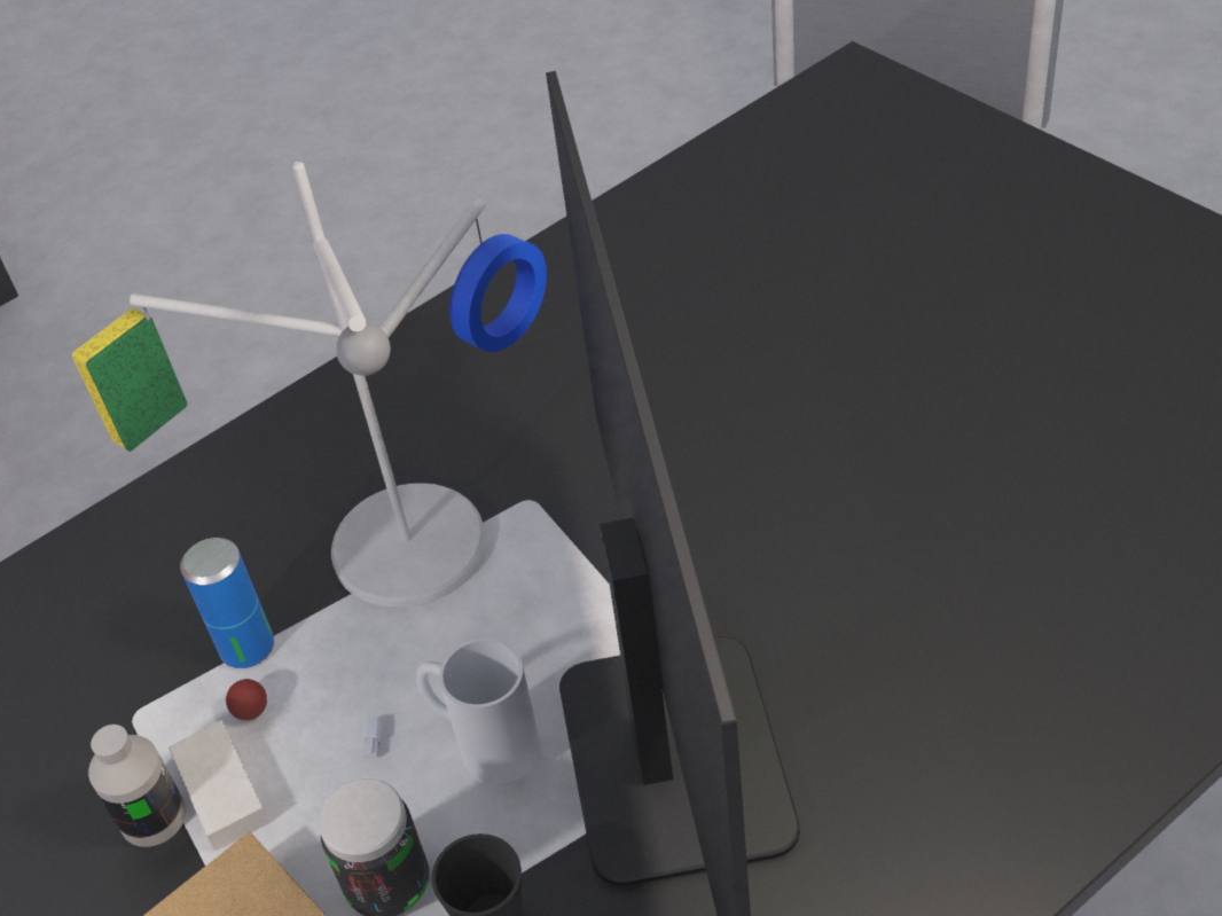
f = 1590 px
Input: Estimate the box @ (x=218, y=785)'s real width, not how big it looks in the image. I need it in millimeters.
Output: 51
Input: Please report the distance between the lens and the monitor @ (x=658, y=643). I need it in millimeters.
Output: 1179
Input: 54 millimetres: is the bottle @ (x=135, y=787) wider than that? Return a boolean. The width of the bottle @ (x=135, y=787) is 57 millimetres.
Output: True
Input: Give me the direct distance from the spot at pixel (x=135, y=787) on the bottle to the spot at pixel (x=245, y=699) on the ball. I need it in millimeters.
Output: 141
